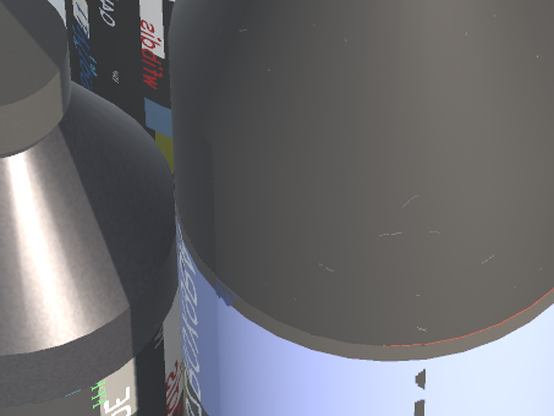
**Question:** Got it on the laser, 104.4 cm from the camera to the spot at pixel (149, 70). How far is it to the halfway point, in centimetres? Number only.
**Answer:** 52.2

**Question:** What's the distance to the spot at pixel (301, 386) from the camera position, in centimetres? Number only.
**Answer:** 85.7

